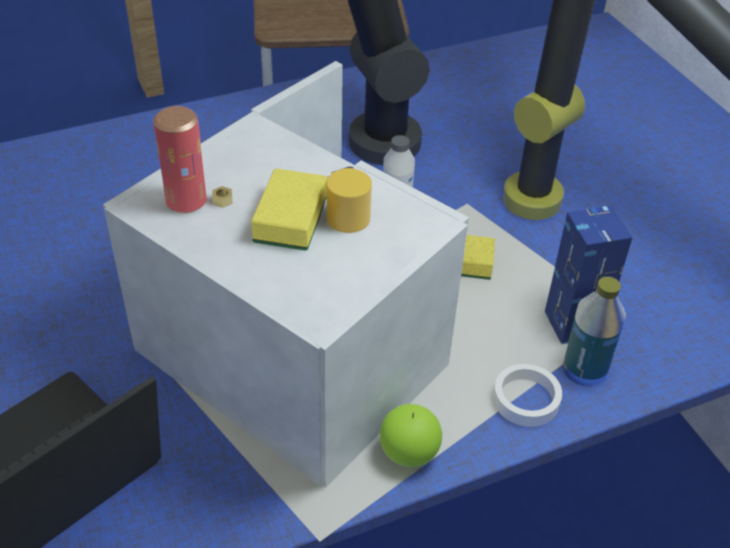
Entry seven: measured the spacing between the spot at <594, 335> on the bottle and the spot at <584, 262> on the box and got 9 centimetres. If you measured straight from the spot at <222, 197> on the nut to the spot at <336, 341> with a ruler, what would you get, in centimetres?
I get 25 centimetres.
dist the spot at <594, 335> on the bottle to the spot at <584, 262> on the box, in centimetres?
Based on your figure, 9 centimetres.
